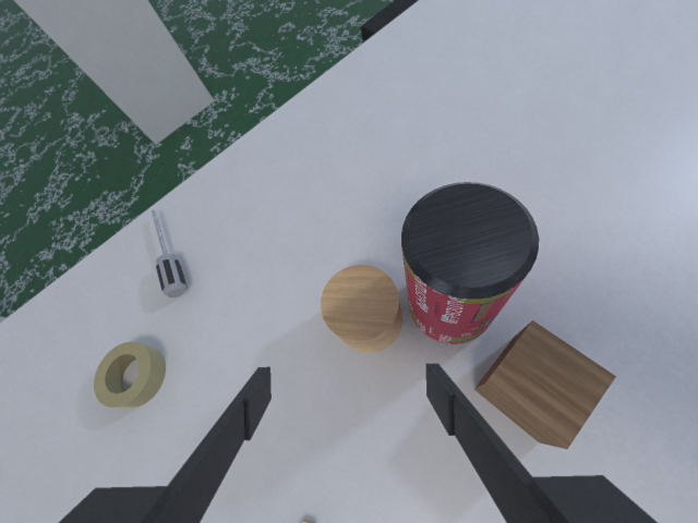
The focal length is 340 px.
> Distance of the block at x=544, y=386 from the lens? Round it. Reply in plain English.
I'd say 20cm.
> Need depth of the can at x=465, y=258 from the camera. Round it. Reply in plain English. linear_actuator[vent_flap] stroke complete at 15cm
Approximately 16cm.
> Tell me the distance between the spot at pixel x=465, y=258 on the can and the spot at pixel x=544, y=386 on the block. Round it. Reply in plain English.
It comes to 10cm.
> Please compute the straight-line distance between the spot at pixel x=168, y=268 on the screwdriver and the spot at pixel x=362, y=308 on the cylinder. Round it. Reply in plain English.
About 20cm, straight-line.
